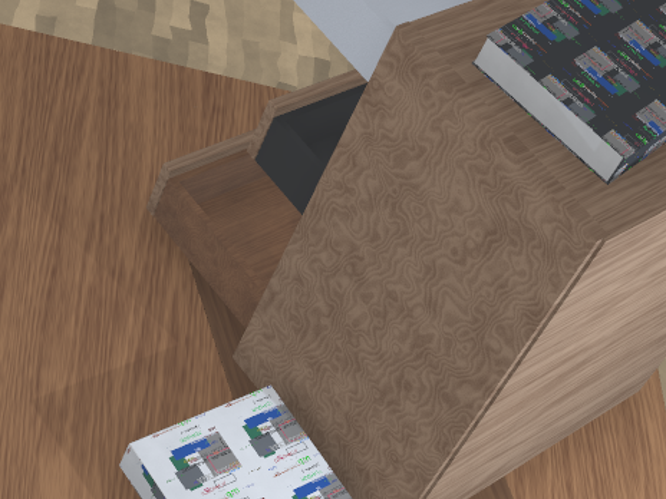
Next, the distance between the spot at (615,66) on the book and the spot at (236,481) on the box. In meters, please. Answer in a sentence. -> The straight-line distance between the spot at (615,66) on the book and the spot at (236,481) on the box is 0.54 m.
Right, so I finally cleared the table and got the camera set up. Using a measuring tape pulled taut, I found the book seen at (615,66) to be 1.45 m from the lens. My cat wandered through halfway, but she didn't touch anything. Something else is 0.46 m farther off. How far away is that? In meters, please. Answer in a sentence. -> That would be 1.91 m.
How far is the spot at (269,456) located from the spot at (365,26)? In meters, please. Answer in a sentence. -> Between the spot at (269,456) and the spot at (365,26), the distance is 0.44 m.
